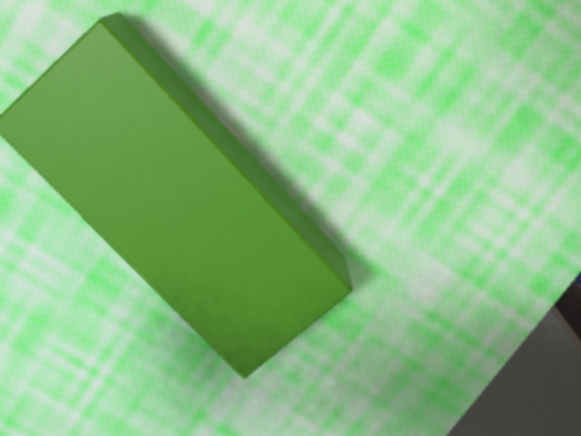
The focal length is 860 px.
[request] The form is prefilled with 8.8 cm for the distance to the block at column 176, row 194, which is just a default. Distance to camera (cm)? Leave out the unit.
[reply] 23.3
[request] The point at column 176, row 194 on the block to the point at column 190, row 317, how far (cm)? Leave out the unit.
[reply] 3.6
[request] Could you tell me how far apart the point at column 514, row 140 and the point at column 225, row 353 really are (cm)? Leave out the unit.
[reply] 10.8
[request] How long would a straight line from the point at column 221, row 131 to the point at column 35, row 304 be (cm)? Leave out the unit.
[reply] 8.5
